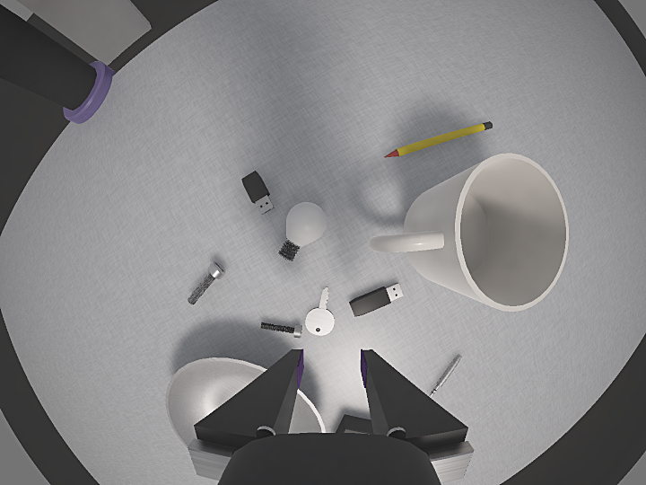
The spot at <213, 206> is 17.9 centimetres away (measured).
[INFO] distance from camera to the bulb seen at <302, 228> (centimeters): 15.3
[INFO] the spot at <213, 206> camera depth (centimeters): 17.9
